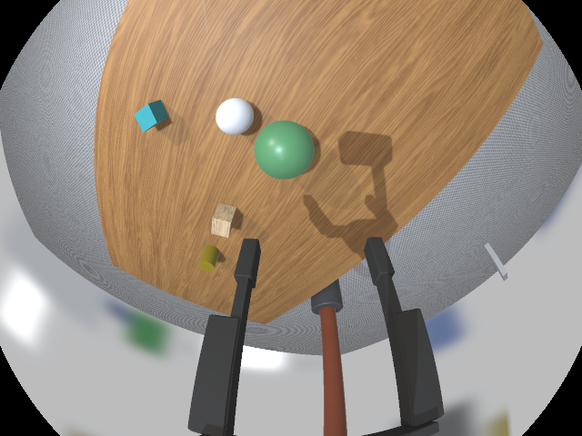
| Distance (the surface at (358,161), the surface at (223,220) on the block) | 21 cm |
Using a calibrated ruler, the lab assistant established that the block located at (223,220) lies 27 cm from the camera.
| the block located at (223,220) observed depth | 27 cm |
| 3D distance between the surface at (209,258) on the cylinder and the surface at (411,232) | 160 cm |
